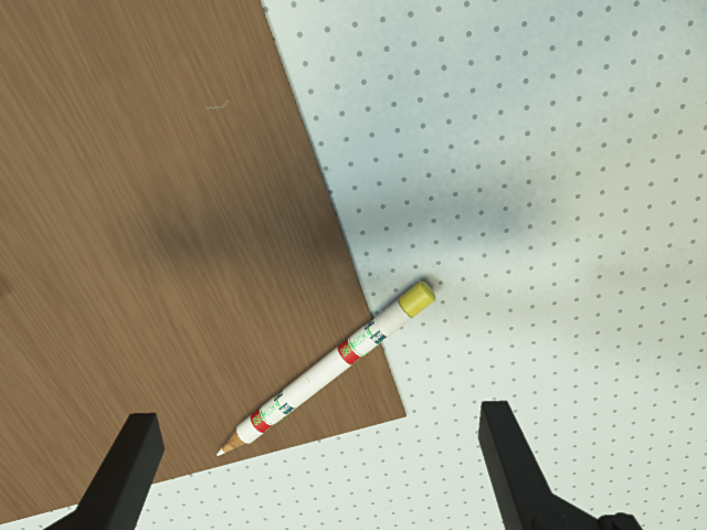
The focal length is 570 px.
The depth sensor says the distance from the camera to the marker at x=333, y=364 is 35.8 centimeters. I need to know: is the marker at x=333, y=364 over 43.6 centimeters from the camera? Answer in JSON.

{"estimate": false}

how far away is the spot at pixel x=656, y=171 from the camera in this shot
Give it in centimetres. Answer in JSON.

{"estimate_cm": 32.6}

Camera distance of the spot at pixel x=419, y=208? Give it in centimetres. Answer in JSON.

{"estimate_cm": 33.1}

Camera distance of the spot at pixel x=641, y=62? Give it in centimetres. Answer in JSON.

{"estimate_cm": 29.9}

